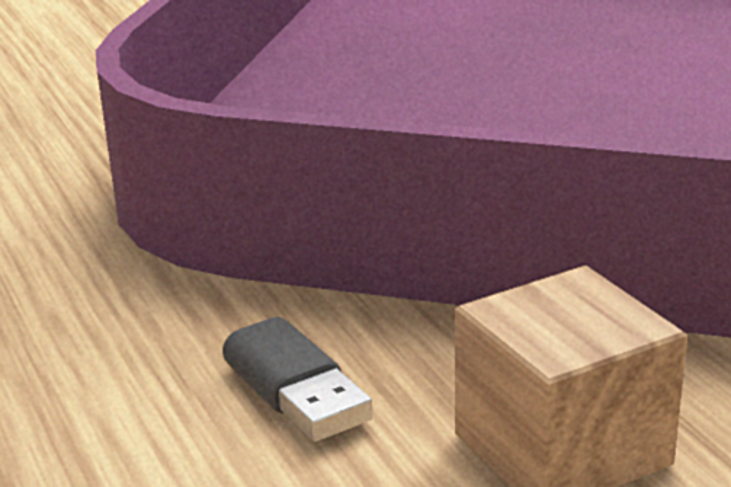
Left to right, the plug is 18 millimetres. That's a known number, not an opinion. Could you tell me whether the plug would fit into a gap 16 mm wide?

no

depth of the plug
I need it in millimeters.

around 331 mm

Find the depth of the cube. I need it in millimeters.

around 283 mm

